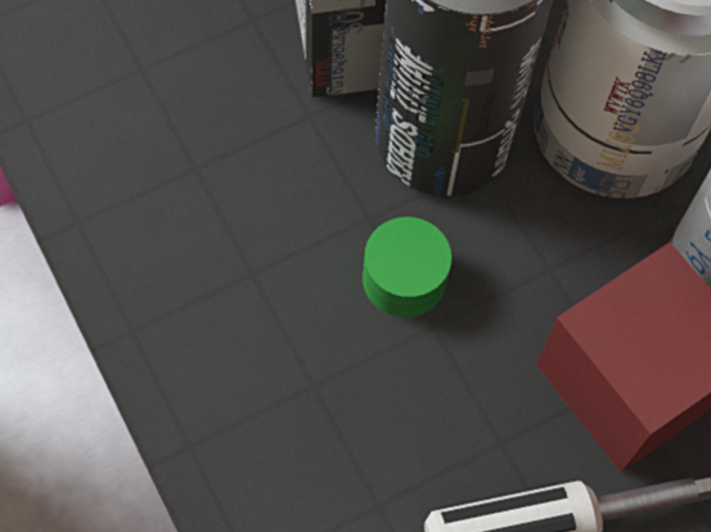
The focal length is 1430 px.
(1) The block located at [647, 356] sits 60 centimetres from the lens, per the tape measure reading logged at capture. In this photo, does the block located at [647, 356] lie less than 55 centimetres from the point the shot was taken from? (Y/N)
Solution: N
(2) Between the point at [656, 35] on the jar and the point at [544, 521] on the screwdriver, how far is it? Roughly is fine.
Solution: about 21 centimetres
